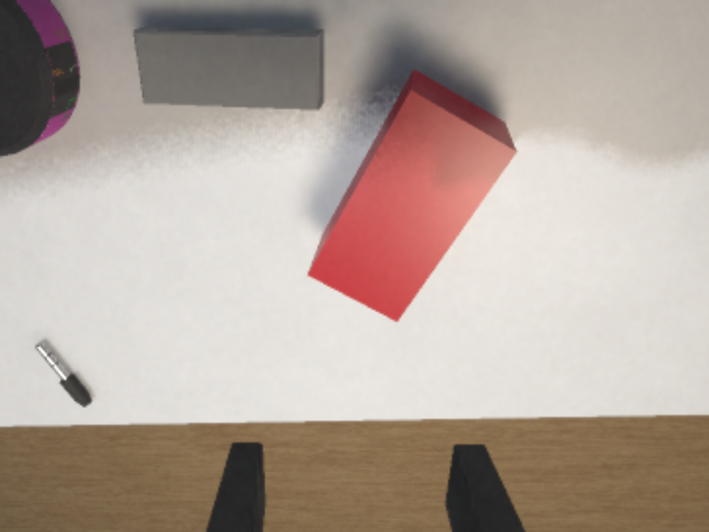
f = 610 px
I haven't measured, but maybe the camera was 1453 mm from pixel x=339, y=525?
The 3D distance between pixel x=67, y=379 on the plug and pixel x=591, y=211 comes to 340 mm.
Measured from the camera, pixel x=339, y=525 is 1381 mm away.
